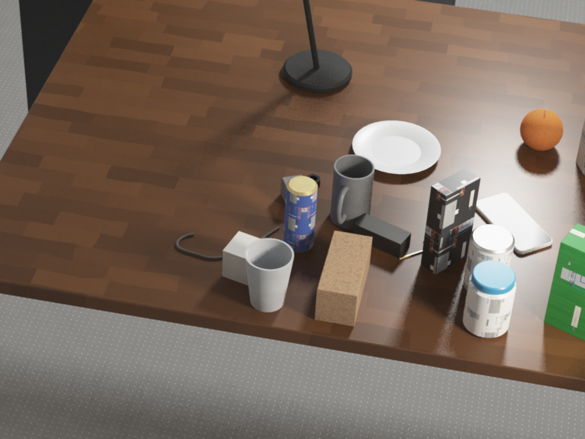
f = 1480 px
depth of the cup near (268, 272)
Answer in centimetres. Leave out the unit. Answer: 238
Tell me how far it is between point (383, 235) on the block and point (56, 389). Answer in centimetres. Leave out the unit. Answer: 126
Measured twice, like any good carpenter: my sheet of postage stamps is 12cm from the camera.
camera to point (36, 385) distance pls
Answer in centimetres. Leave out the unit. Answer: 354
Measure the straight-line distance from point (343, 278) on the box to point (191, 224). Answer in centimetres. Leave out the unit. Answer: 34
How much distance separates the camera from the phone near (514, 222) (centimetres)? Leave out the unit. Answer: 265
